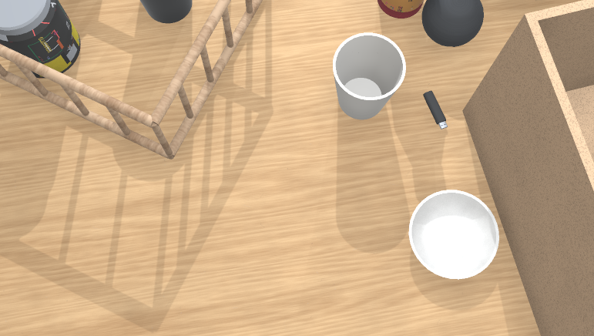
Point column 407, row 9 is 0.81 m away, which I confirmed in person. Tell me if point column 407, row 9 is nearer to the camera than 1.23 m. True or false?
true
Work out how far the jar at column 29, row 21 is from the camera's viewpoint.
about 0.7 m
